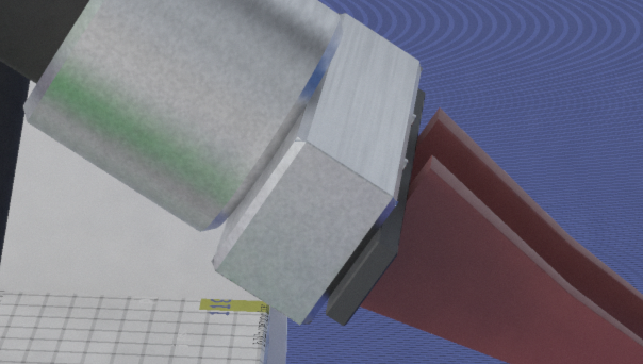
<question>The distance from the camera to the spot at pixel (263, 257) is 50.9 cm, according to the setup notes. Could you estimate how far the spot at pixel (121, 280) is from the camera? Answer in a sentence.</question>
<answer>It's 123.9 cm away.</answer>
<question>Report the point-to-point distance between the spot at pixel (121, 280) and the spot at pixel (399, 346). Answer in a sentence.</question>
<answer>I get 161.2 cm.</answer>
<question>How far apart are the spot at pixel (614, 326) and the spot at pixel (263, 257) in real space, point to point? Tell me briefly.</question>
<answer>9 cm</answer>
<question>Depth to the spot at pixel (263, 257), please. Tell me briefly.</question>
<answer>50.9 cm.</answer>
